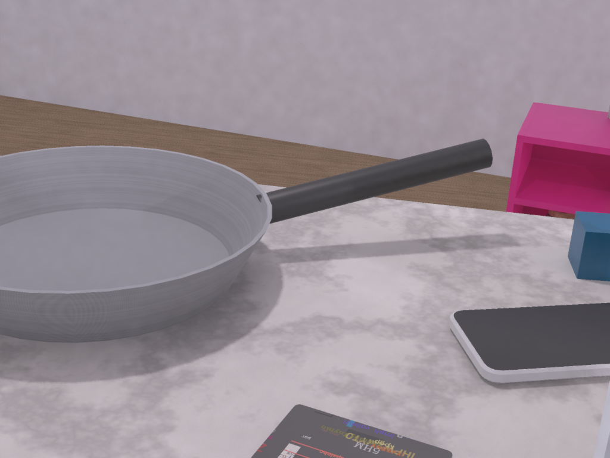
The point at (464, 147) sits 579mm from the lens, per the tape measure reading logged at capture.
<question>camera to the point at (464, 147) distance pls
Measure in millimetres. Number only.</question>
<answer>579</answer>
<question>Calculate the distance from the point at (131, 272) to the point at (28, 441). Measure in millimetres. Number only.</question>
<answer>155</answer>
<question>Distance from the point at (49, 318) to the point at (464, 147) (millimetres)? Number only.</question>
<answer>277</answer>
